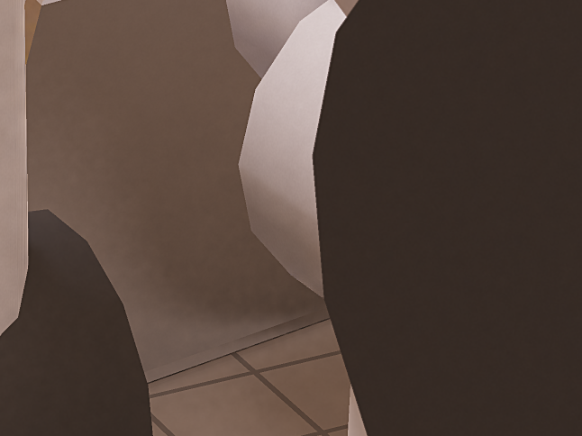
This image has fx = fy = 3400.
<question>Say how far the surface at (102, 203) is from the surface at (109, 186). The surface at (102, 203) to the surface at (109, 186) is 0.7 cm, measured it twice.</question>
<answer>I'll go with the given 0.7 cm.</answer>
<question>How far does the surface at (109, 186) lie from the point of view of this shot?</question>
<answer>The camera is 106.4 cm from the surface at (109, 186).</answer>
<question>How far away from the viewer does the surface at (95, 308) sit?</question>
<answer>That's 85.2 cm.</answer>
